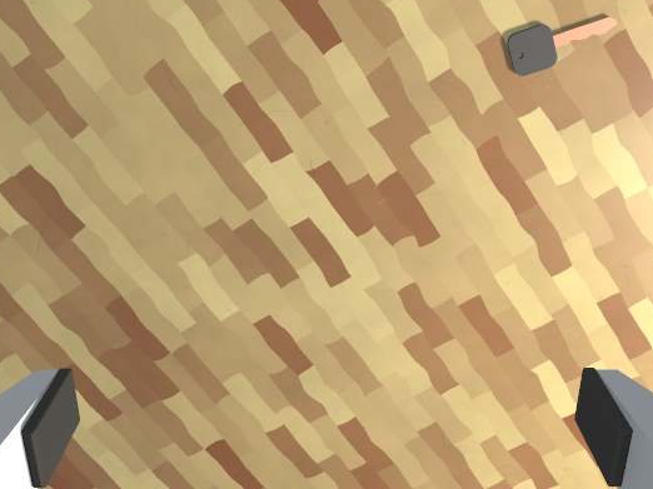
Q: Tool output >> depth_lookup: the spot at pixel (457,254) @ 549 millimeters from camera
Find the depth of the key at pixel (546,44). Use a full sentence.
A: The camera is separated from the key at pixel (546,44) by 478 millimeters.
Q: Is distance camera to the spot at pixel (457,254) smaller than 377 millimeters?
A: no
